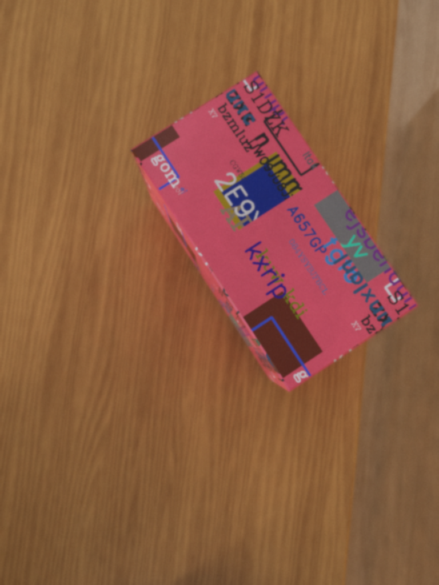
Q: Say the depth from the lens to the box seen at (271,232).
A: Roughly 21.4 centimetres
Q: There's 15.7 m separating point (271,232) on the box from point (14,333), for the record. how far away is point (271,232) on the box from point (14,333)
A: I think there's been a mix-up: it looks like 15.7 centimetres, not 15.7 m.
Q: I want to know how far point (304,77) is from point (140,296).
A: Roughly 15.4 centimetres
